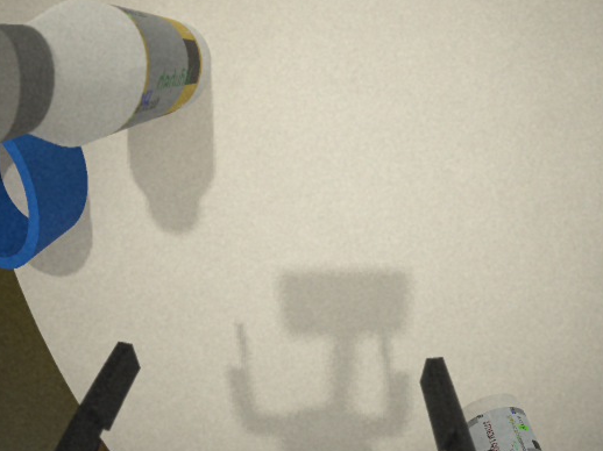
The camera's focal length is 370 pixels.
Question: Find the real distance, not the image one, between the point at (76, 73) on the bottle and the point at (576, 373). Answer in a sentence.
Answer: Measured point to point, the point at (76, 73) on the bottle and the point at (576, 373) are 14.8 inches apart.

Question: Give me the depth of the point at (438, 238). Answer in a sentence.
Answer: The z-distance from the camera to the point at (438, 238) is 7.9 inches.

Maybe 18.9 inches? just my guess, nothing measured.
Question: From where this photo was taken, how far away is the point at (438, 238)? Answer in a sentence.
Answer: The depth of the point at (438, 238) is 7.9 inches.

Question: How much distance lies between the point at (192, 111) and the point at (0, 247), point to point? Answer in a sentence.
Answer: Taking depth into account, the point at (192, 111) and the point at (0, 247) are 5.9 inches apart.

